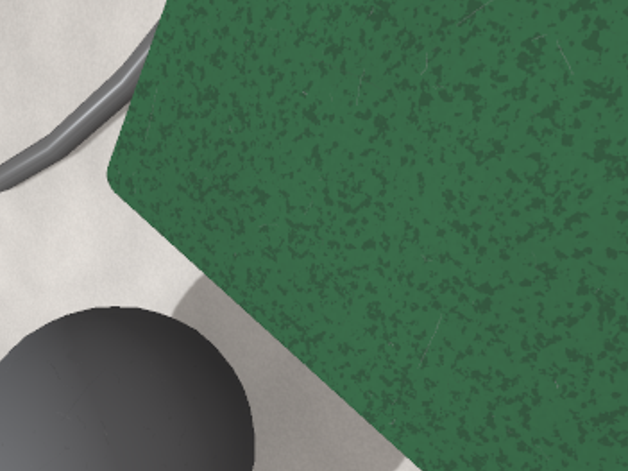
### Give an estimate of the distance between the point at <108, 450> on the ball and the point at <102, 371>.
1.4 centimeters

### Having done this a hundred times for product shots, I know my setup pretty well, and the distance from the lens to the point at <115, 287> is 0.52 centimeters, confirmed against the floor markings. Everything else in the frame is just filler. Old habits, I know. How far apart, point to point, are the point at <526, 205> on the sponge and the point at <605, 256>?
1 centimeter

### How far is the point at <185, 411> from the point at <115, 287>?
6.3 centimeters

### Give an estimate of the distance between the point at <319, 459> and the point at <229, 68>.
8.4 centimeters

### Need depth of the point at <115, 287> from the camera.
0.52 centimeters can't be right. It looks like about 16.5 centimeters.

